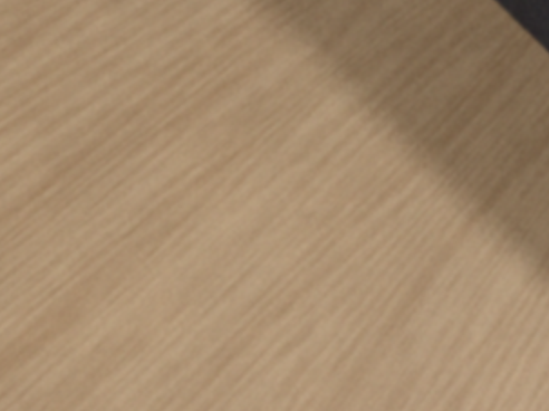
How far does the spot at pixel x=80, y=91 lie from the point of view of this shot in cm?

37.8

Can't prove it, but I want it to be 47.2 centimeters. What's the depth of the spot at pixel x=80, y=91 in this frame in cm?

37.8

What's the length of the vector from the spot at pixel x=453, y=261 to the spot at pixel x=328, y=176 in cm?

6.8

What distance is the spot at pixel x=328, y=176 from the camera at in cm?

40.2

